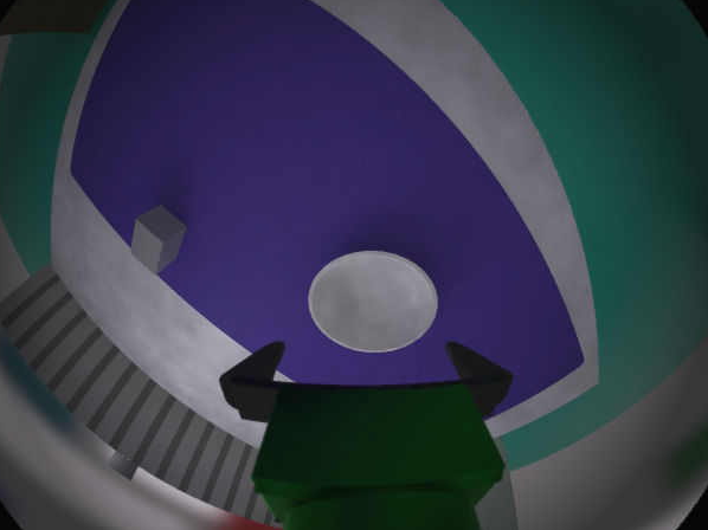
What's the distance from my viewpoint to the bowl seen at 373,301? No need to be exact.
about 22 centimeters
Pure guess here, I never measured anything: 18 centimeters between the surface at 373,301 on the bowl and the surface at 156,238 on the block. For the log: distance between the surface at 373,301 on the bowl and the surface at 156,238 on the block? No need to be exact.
about 20 centimeters
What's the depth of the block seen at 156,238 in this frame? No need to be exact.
about 18 centimeters
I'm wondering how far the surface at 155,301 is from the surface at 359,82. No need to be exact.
about 33 centimeters
